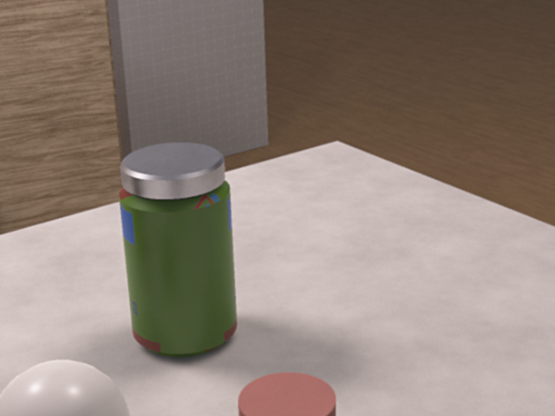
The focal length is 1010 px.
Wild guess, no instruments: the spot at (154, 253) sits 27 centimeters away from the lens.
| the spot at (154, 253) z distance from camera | 57.3 centimeters. |
